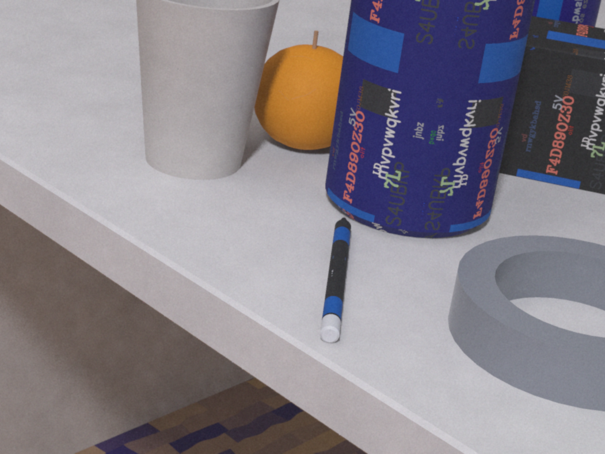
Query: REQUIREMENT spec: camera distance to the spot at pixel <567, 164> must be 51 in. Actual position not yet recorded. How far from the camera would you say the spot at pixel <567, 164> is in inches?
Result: 26.2 in.
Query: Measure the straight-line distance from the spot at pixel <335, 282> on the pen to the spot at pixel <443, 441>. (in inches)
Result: 4.1 in.
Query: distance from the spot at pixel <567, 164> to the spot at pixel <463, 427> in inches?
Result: 10.6 in.
